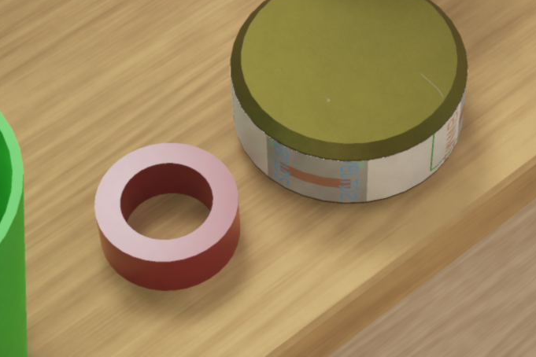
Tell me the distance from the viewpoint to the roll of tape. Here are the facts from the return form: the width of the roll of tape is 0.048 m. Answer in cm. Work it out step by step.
Physical span: about 4.8 cm (your figure)
Opposite edges: (98, 228), (237, 205)
Apparent span = sqrt((237 - 98)^2 + (228 - 205)^2) = 141 px
Focal length: about 1730 px
Distance from the camera = focal length * physical span / apparent span = 1730 * 4.8 / 141 = 58.9 cm
